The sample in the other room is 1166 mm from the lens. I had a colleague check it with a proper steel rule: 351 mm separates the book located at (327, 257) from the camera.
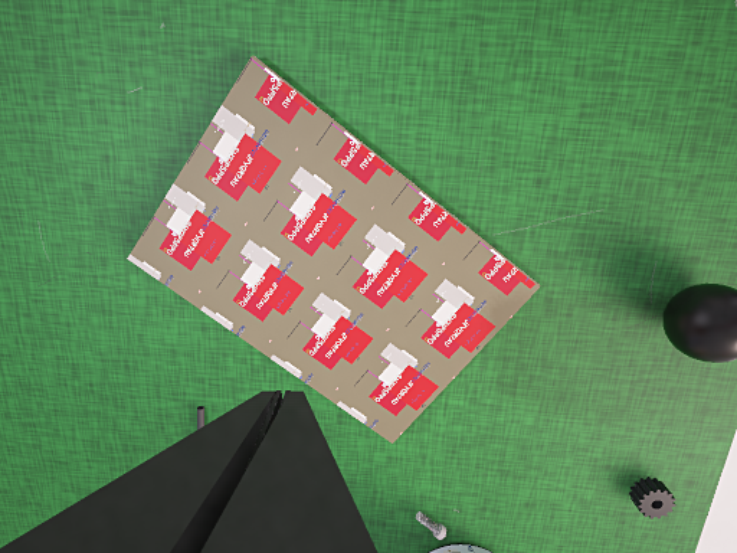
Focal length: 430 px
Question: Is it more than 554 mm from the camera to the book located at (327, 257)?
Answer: No

